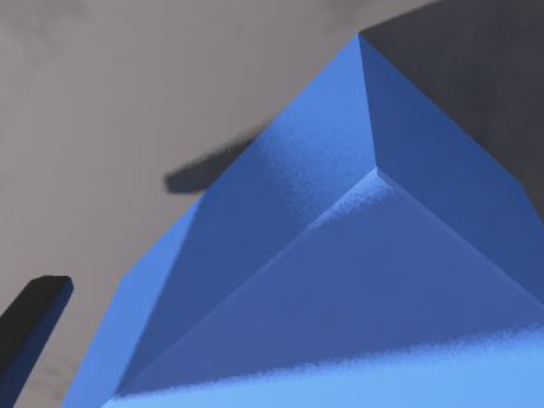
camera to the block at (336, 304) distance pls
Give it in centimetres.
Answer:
6cm
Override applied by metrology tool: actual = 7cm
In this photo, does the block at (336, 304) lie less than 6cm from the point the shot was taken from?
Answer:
no
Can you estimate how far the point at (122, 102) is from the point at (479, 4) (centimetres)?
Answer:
7cm
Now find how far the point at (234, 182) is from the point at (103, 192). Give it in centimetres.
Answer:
4cm
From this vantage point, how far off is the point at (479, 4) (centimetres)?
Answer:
9cm
